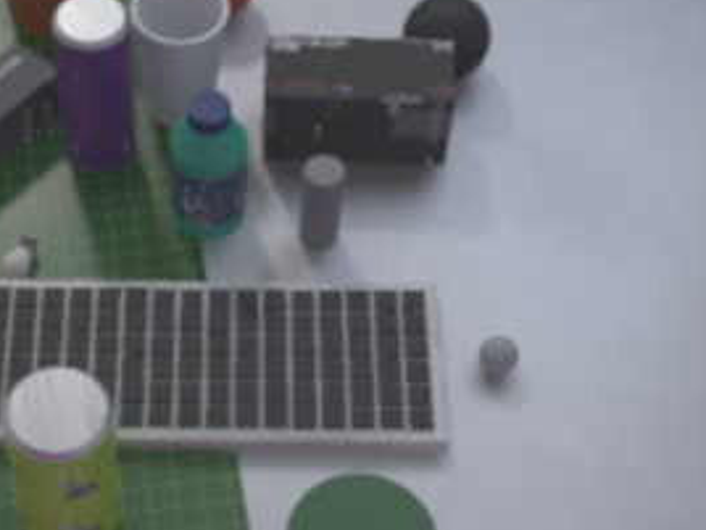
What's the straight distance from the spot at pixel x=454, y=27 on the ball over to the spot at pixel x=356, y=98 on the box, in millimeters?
About 107 millimeters, straight-line.
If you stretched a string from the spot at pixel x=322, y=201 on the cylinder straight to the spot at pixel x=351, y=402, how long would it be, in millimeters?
144 millimeters
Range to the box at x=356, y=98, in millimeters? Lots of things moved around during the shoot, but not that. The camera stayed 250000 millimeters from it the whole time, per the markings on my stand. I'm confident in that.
250000 millimeters can't be right. It looks like about 1212 millimeters.
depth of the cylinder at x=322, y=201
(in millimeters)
Around 1169 millimeters.
